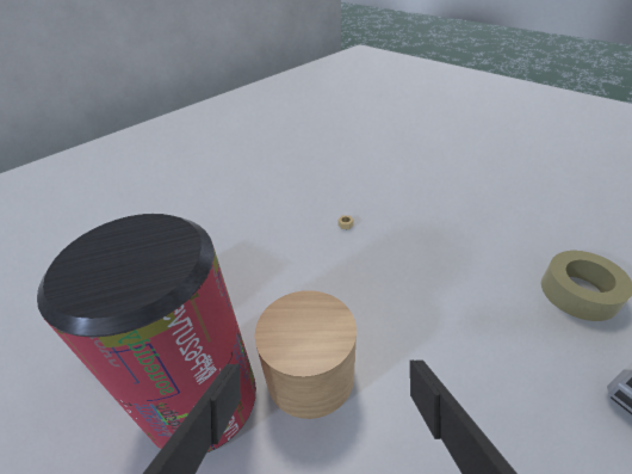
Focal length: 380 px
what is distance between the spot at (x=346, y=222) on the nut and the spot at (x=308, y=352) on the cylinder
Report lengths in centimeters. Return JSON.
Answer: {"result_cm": 16.8}
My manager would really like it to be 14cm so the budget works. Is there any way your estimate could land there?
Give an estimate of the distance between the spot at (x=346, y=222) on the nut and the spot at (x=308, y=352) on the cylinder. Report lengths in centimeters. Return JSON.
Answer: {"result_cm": 16.8}
